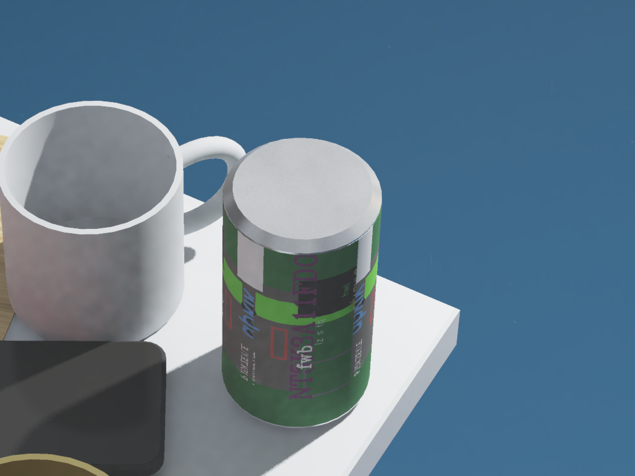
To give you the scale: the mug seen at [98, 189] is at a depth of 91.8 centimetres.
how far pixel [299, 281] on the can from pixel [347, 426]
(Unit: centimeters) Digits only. 7.8
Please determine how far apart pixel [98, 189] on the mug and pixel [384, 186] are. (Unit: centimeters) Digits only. 94
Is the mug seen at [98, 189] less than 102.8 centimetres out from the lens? Yes.
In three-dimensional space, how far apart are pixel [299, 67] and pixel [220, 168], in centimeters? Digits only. 11.9
